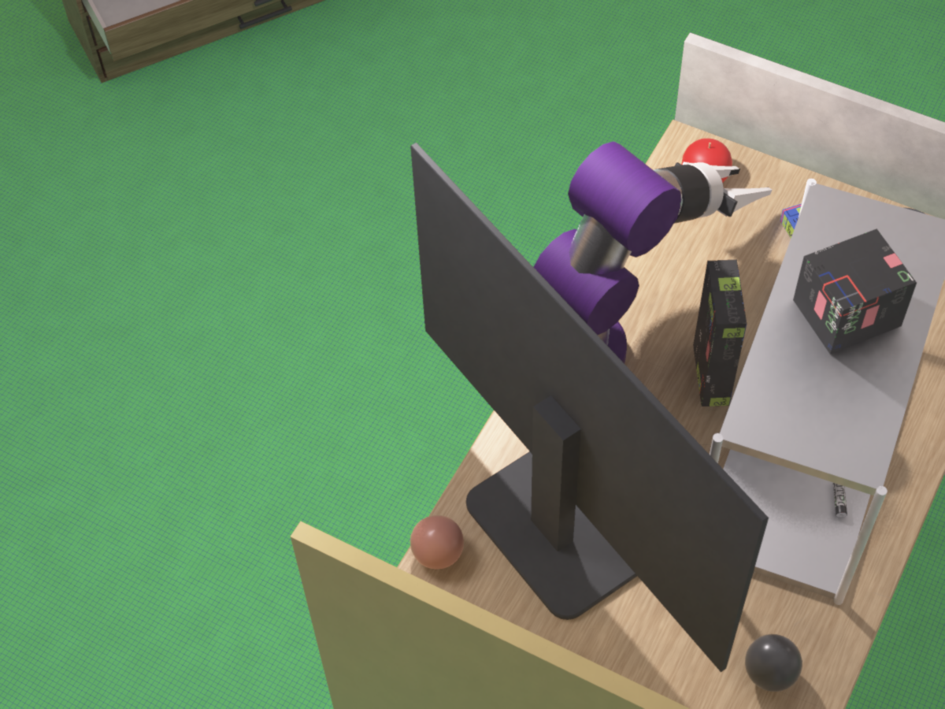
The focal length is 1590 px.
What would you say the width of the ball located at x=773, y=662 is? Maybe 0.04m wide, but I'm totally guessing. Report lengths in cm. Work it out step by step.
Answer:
Distance from the camera ≈ 184.8 cm
Opposite edges: (745, 662), (802, 662)
Span in pixels = 802 - 745 = 57 px
Real span = distance from the camera × span in pixels / focal length = 184.8 × 57 / 1590 = 6.6 cm
